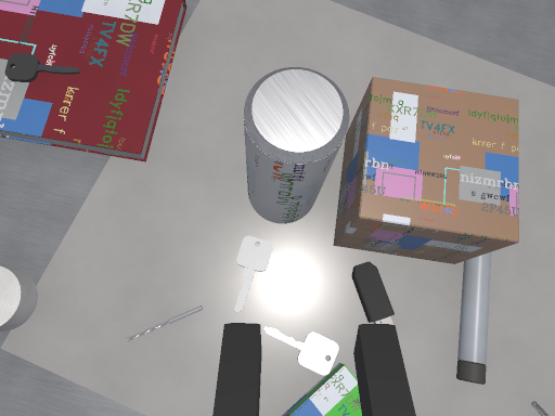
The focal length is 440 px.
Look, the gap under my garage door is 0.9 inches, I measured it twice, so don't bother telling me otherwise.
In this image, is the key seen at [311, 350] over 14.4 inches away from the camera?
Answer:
nope
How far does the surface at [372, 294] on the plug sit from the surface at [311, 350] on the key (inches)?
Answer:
2.3 inches
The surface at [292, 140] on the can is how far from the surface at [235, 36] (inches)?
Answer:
8.3 inches
